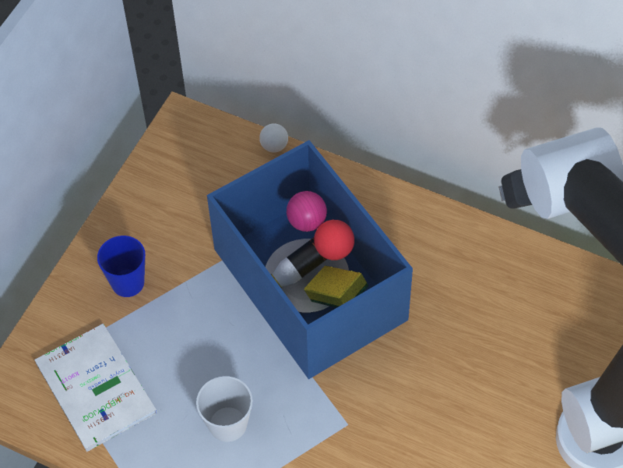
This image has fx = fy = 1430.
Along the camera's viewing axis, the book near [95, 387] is 2.34 m out.
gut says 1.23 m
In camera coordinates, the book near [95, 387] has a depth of 2.34 m.
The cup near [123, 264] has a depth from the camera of 2.45 m.
